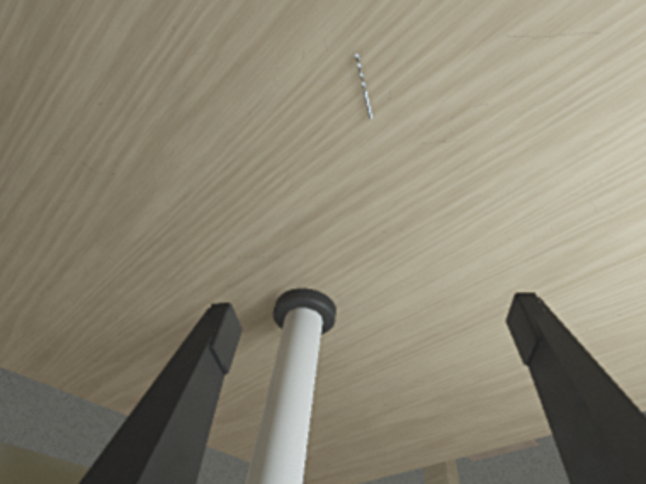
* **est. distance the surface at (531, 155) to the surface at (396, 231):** 0.164m
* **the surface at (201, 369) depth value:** 0.112m
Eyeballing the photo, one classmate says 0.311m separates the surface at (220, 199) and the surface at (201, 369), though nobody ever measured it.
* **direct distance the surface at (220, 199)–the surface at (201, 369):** 0.306m
